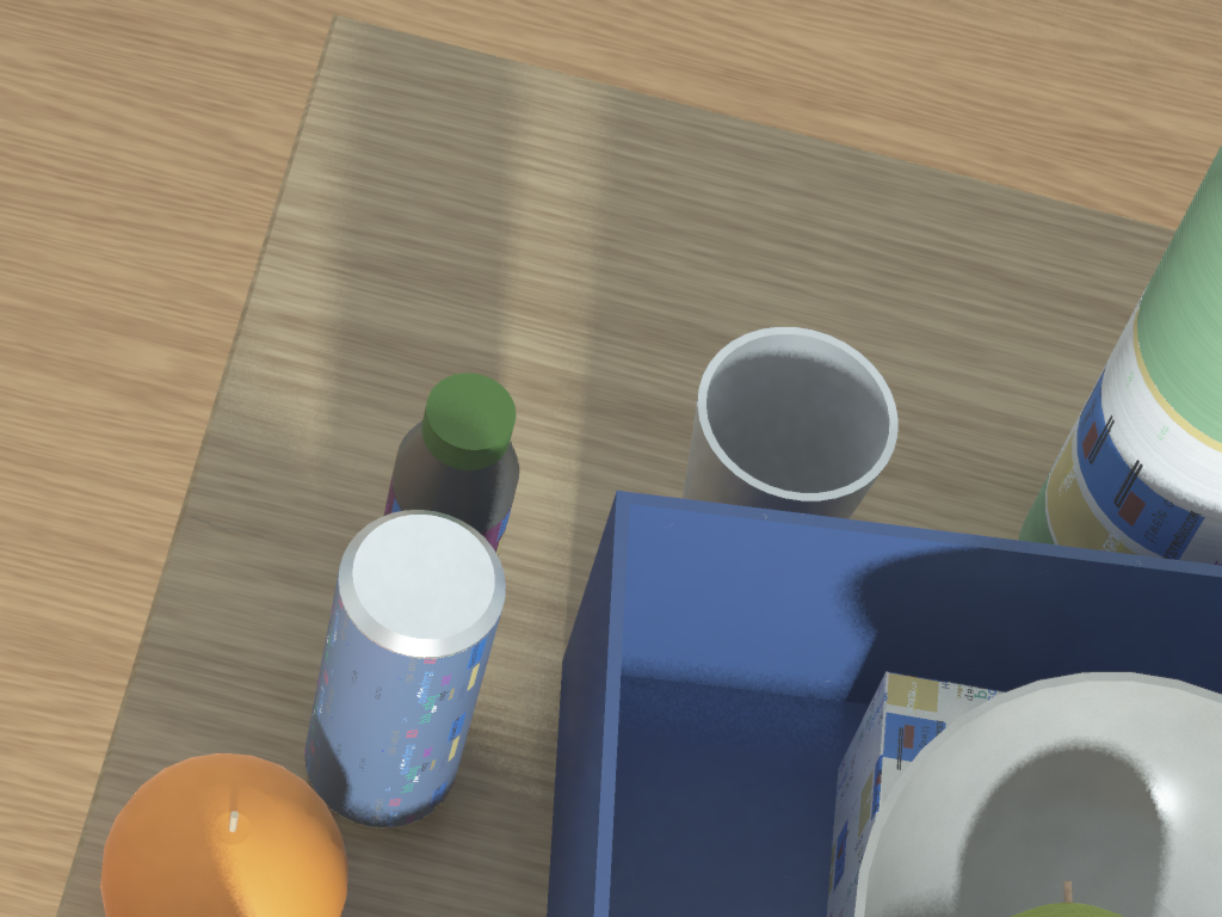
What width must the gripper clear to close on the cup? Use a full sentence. The cup has a width of 7 cm.
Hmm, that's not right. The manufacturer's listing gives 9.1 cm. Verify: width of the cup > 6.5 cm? yes
